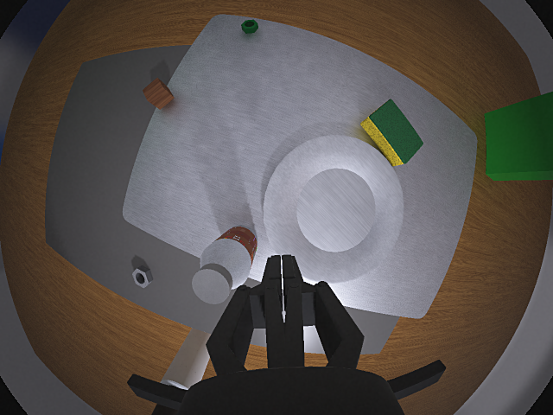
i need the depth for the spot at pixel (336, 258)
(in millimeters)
280
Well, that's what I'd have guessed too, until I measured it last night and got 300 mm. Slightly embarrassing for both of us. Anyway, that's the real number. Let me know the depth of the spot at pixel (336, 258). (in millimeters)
300
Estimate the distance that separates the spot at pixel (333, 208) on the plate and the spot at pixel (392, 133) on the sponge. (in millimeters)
150
